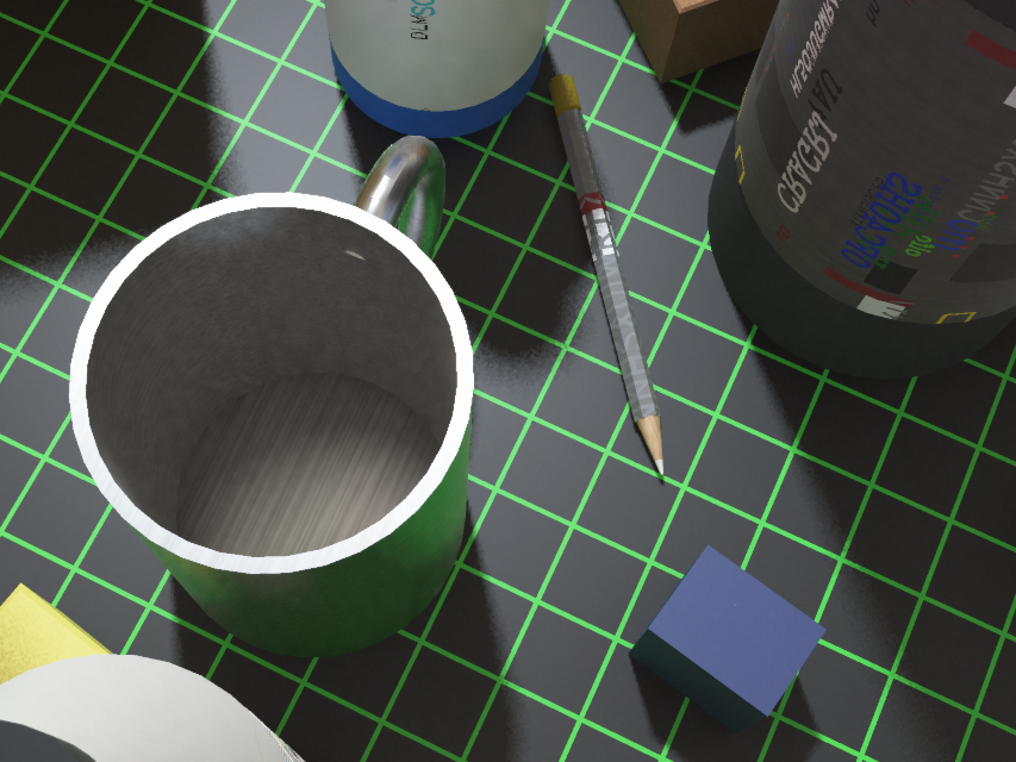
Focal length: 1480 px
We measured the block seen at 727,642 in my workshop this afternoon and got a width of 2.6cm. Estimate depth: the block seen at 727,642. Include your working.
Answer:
Actual size ≈ 2.6 cm (given)
Edges: (667, 600), (787, 686)
Apparent size = √((787 − 667)² + (686 − 600)²) = 148 px
Depth = focal length × actual size ÷ apparent size = 1480 × 2.6 ÷ 148 = 26.0 cm
